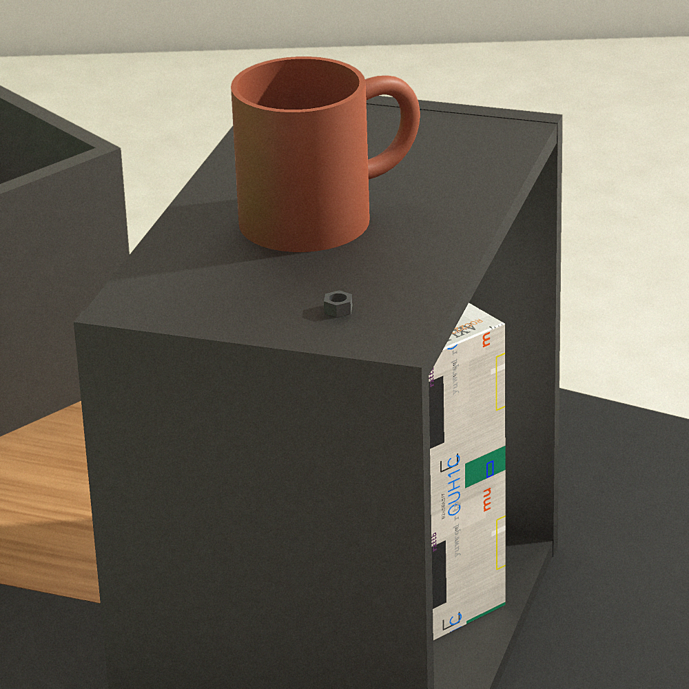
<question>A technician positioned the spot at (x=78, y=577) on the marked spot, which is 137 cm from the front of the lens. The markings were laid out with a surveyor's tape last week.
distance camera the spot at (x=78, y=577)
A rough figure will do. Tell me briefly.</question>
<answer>The camera is 137 cm from the spot at (x=78, y=577).</answer>
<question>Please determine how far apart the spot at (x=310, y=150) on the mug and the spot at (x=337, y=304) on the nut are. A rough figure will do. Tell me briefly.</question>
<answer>It comes to 7 cm.</answer>
